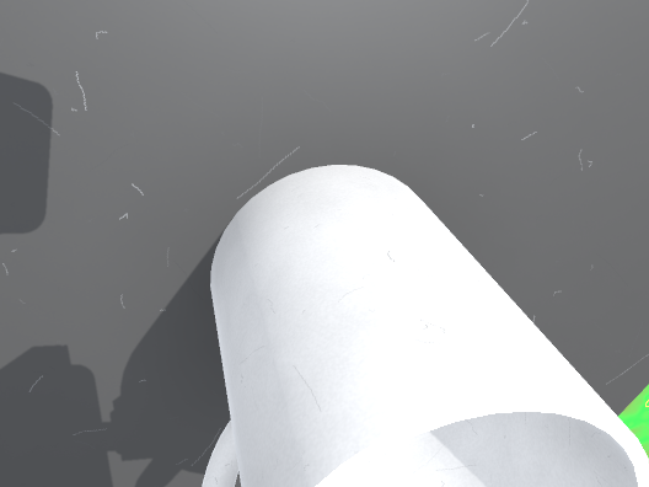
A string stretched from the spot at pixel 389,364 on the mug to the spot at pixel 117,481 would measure 0.164 m.
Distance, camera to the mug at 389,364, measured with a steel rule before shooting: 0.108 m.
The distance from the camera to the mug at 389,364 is 0.108 m.
